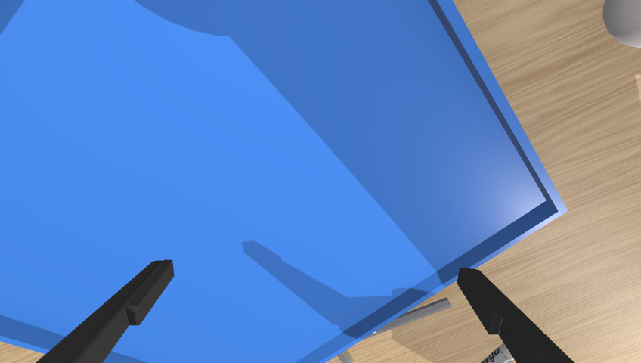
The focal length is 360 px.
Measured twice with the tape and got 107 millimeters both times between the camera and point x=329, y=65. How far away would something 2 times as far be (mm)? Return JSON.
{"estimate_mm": 214}
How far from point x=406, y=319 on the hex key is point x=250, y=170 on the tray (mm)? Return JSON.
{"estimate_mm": 123}
